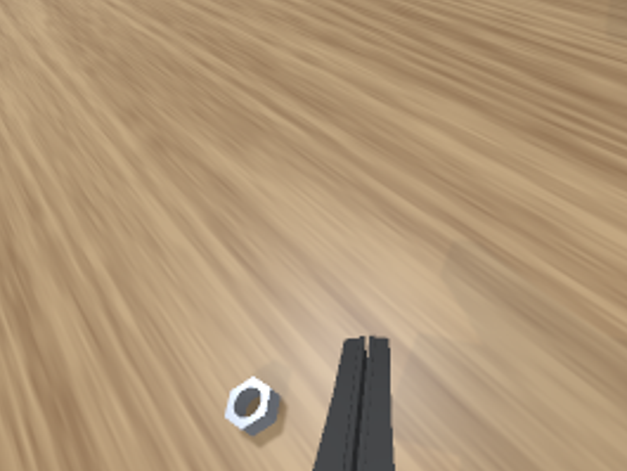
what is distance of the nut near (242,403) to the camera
0.173 meters
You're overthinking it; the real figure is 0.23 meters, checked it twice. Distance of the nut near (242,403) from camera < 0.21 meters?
no
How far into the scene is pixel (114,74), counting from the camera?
0.465 meters
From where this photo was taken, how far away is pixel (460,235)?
0.235 meters
